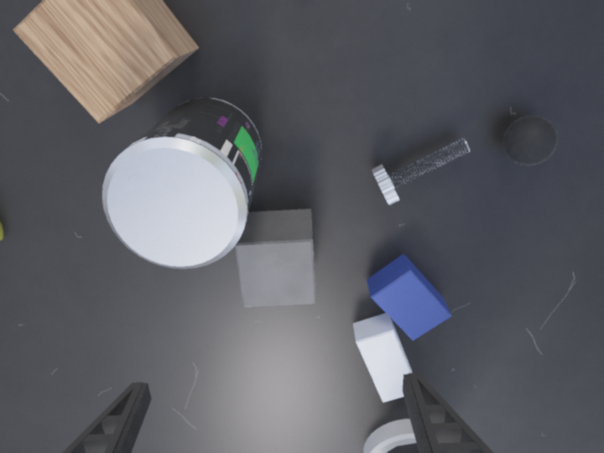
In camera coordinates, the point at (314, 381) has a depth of 43 cm.
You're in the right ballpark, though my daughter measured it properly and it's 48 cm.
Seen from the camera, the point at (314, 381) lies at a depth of 48 cm.
